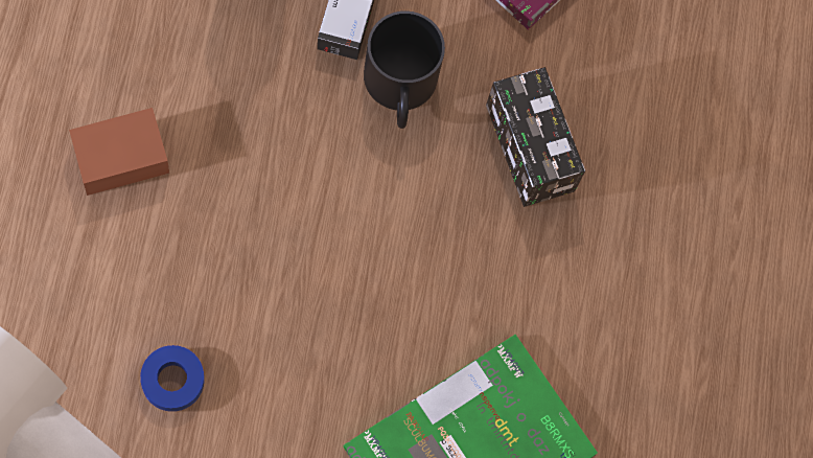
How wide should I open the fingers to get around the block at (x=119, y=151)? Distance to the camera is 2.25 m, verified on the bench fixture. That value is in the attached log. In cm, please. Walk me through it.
Depth = 225.0 cm (your figure)
Edge pixels: (77, 162), (161, 140)
Size in pixels = sqrt((161 - 77)^2 + (162 - 140)^2) = 87 px
Focal length: about 1840 px
Real size = depth * size in pixels / focal length = 225.0 * 87 / 1840 = 10.6 cm
